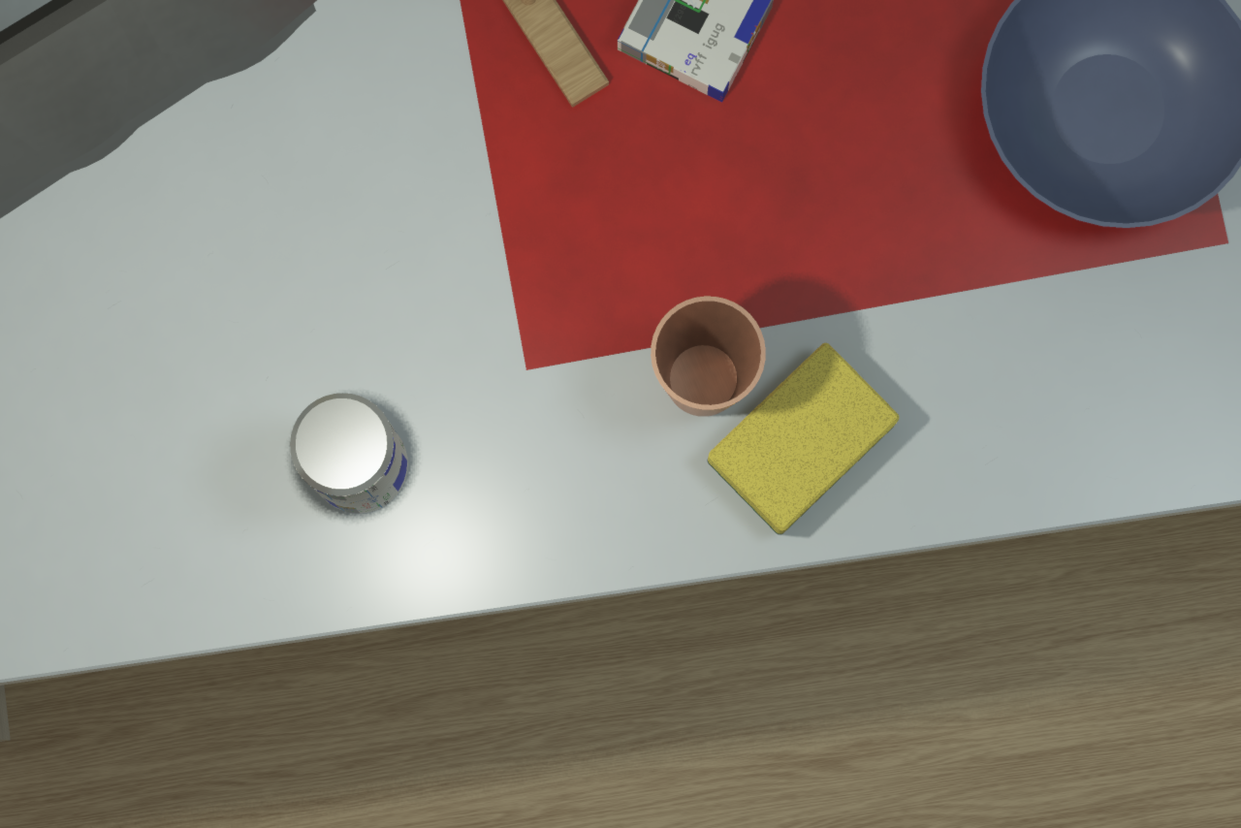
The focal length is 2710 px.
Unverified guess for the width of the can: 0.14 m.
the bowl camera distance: 1.87 m
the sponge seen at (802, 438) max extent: 0.11 m
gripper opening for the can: 0.06 m
